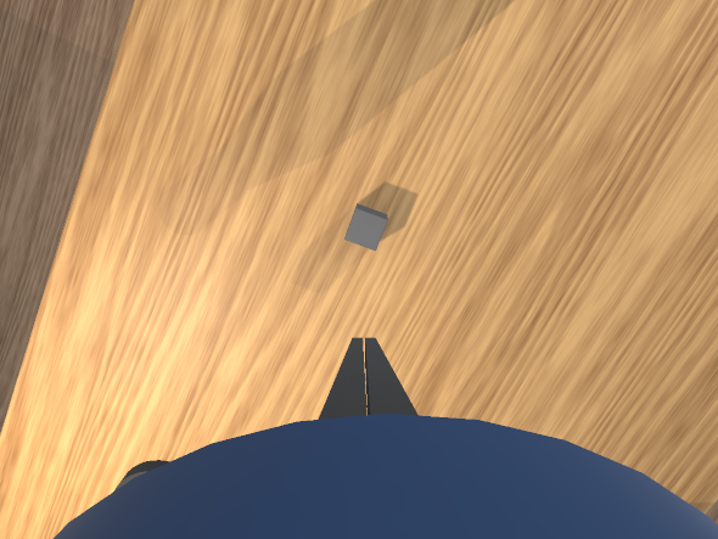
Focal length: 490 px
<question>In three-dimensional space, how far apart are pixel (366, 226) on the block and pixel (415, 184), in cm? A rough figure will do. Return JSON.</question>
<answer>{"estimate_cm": 6}</answer>
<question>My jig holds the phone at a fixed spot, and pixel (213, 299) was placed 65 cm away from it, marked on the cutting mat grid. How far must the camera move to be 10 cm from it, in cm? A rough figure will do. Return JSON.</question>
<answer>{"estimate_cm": 55}</answer>
